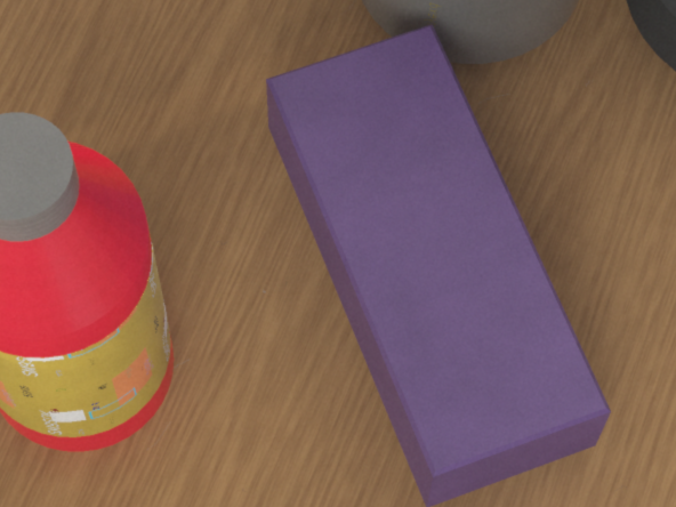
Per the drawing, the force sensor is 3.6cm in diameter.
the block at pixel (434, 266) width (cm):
6
